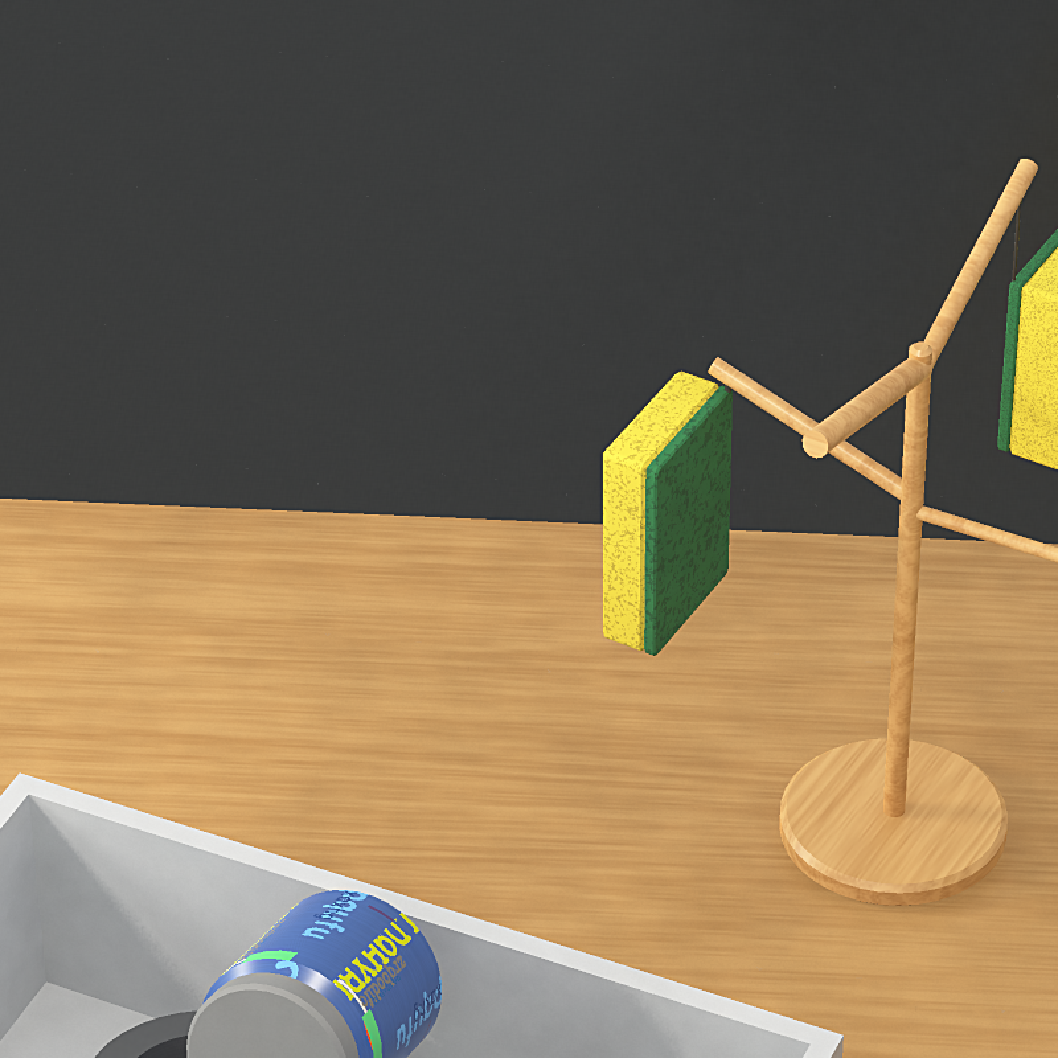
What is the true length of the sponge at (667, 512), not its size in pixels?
12 cm

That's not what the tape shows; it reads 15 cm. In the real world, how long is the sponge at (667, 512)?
15 cm

